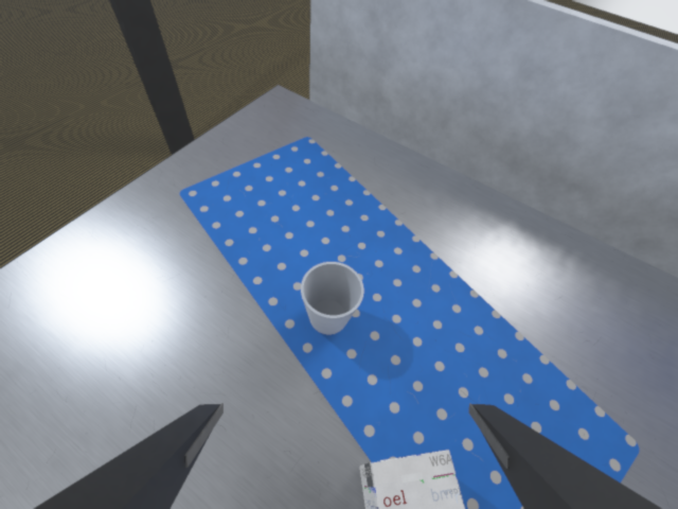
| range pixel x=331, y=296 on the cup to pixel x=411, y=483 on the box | 9 inches |
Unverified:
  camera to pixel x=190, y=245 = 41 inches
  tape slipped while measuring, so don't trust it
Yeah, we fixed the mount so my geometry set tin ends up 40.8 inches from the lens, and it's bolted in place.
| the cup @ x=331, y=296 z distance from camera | 18.4 inches |
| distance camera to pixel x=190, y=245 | 20 inches |
